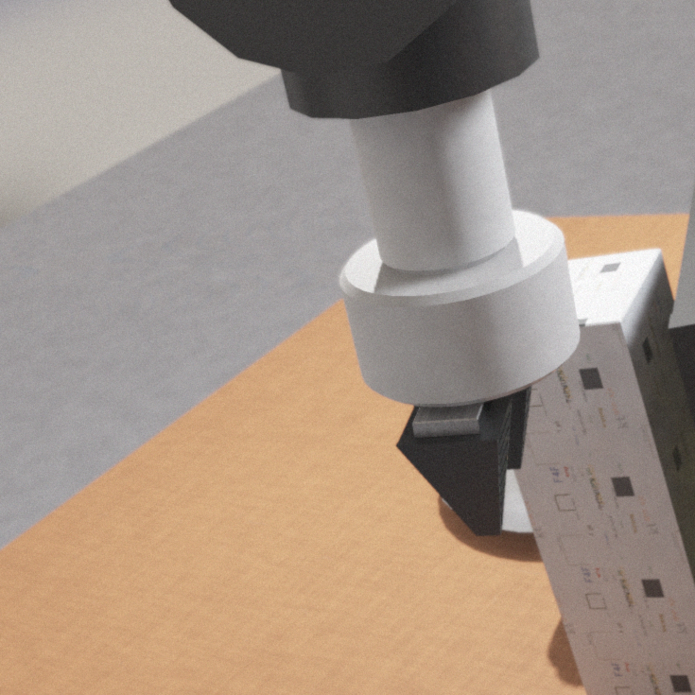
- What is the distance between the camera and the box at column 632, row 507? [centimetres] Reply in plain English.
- The camera is 63.1 cm from the box at column 632, row 507.
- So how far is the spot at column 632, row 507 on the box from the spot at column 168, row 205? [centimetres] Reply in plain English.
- About 432.8 cm apart.
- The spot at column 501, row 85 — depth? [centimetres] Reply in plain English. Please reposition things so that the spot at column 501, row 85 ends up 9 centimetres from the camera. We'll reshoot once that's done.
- The spot at column 501, row 85 sits about 488.2 cm away.
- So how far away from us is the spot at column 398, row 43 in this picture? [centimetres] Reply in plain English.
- Its depth is about 38.7 cm.
